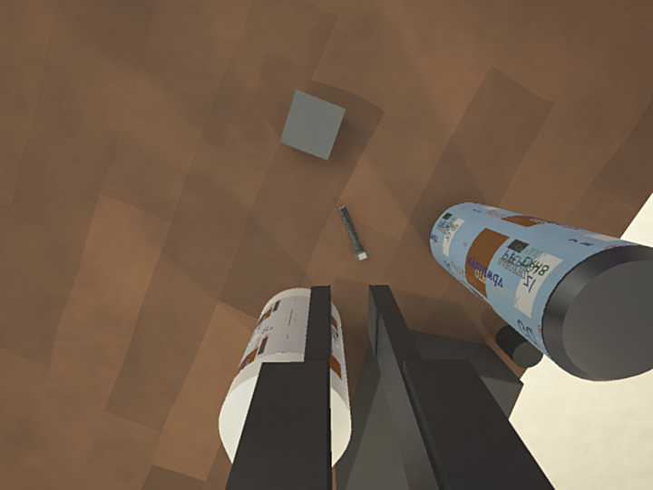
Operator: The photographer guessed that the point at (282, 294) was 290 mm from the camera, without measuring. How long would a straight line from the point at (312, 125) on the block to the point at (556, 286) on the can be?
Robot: 146 mm
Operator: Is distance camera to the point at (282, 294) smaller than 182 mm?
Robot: no
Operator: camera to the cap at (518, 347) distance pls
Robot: 234 mm
